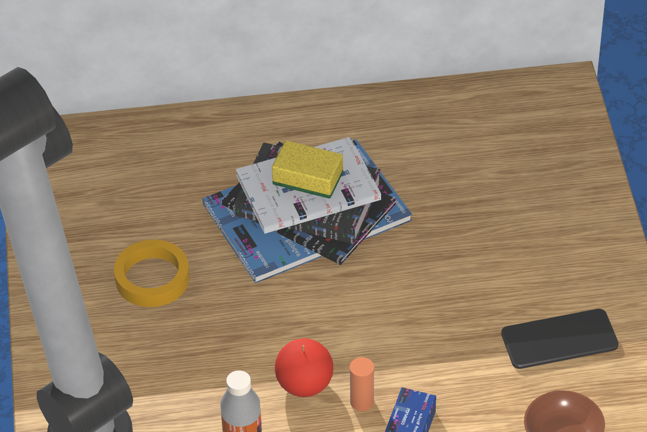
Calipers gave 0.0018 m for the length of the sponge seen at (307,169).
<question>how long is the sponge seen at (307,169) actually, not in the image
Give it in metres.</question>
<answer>That 0.0018 m doesn't fit this picture. I'd estimate 0.09 m.</answer>
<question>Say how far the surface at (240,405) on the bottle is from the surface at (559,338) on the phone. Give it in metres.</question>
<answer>0.48 m</answer>
